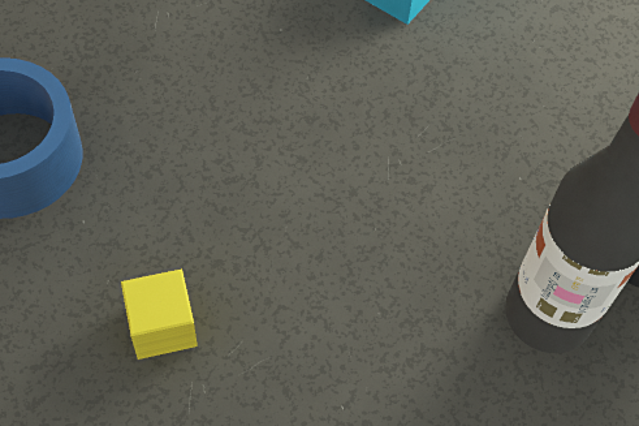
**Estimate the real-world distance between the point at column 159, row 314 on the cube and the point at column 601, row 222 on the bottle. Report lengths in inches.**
10 inches

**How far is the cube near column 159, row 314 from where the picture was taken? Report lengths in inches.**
24 inches

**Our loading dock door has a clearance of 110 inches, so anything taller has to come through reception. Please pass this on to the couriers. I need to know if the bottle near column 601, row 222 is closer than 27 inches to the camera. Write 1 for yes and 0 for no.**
1

